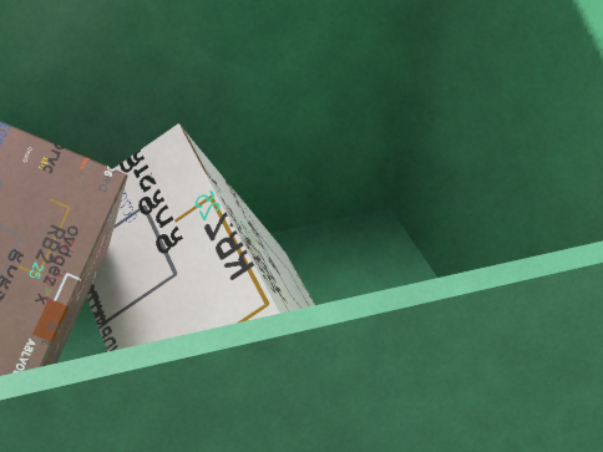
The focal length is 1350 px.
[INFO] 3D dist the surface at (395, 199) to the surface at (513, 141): 123 mm
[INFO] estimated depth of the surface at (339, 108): 590 mm
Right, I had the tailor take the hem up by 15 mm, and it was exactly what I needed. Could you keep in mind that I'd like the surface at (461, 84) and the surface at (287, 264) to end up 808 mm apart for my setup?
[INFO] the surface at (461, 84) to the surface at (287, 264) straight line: 101 mm
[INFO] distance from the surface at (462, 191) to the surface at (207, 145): 109 mm
